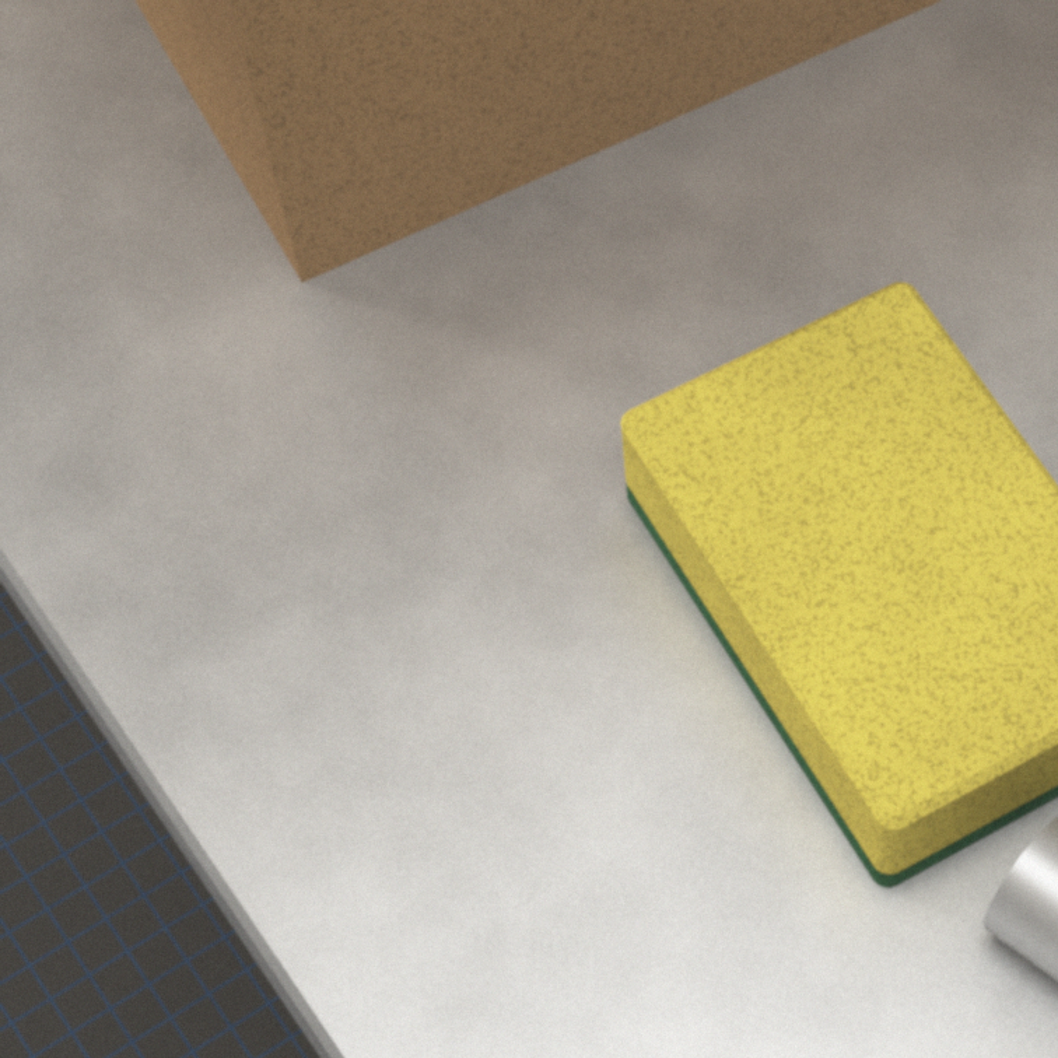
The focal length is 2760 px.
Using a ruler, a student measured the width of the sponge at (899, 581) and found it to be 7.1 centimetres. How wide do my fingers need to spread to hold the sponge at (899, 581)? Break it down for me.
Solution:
Physical size = 7.1 cm, as given
So the width is 7.1 cm.
